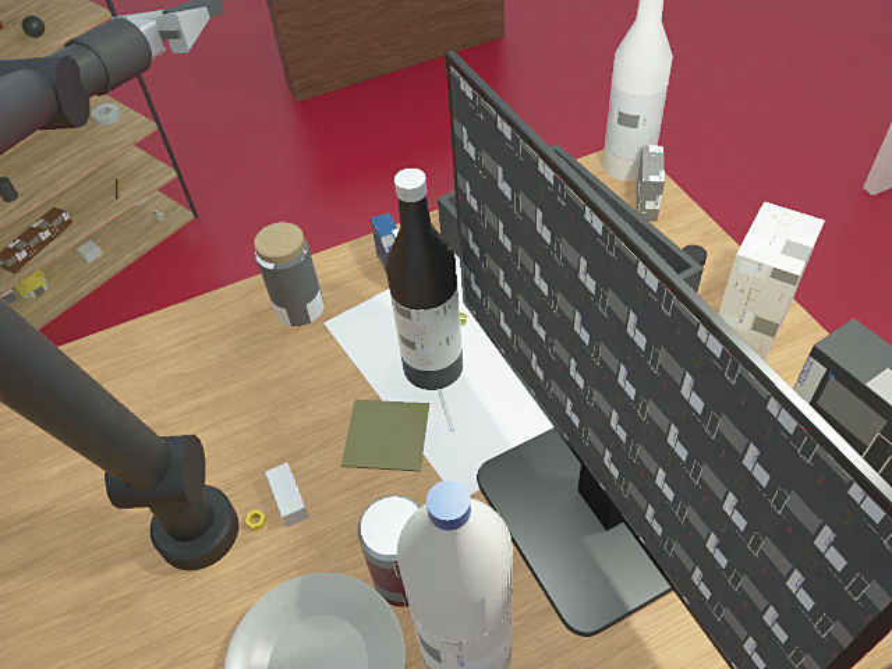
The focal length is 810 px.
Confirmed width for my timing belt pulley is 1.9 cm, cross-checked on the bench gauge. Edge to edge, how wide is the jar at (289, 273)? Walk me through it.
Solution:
Distance from the camera ≈ 99.9 cm
Opposite edges: (265, 282), (313, 266)
Size in pixels = √((313 − 265)² + (282 − 266)²) = 51 px
Physical size = distance from the camera × size in pixels / focal length = 99.9 × 51 / 810 = 6.3 cm
